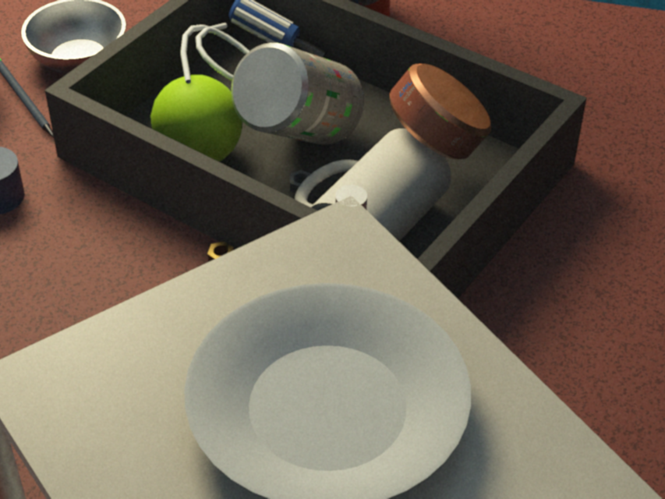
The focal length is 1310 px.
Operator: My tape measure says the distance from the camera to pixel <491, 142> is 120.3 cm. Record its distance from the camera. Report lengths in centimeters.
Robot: 120.3 cm, as you mentioned.
